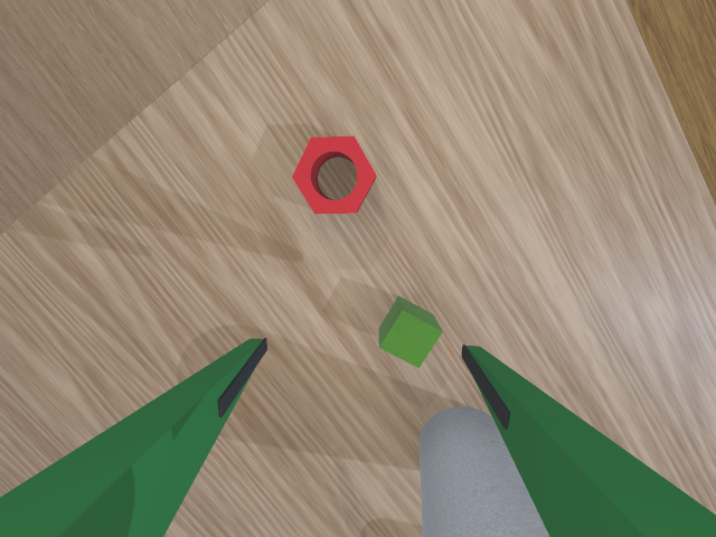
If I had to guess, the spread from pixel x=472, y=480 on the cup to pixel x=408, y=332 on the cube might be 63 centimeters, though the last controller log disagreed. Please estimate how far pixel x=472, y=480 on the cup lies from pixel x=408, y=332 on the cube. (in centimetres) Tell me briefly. Somewhere around 7.6 centimeters.
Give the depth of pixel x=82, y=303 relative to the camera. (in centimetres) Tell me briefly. Roughly 20 centimeters.
